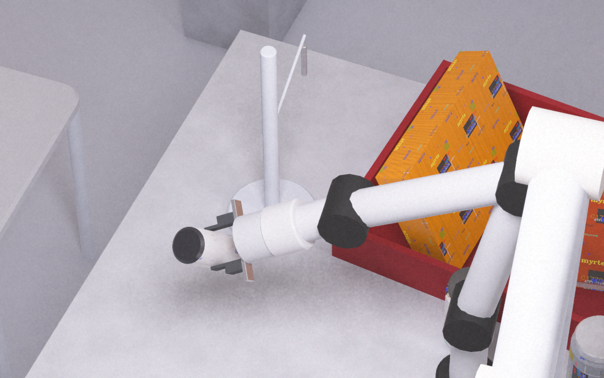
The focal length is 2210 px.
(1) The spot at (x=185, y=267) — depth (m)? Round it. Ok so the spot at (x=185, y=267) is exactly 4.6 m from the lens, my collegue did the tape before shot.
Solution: 4.6 m.
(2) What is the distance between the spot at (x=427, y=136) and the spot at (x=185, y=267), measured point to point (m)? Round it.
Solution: Approx. 0.6 m.
